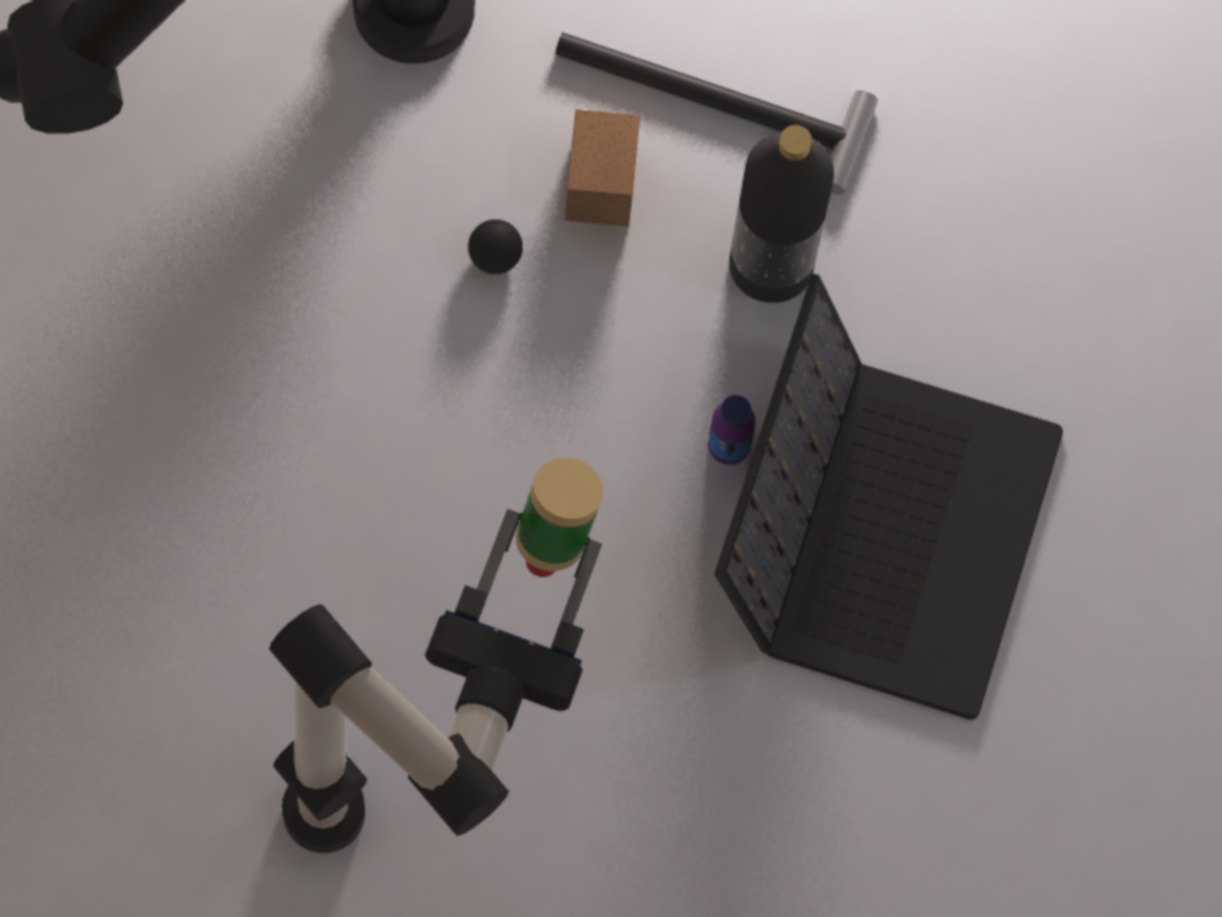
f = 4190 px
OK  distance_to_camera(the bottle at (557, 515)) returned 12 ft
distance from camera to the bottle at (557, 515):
12 ft
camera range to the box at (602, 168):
14 ft
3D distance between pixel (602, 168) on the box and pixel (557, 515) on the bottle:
2 ft
